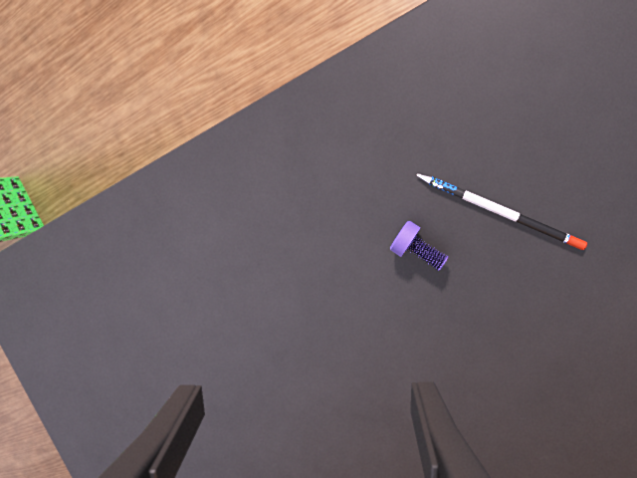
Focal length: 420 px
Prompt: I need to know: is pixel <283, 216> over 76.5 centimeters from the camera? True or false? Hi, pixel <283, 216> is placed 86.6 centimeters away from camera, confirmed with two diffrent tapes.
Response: True

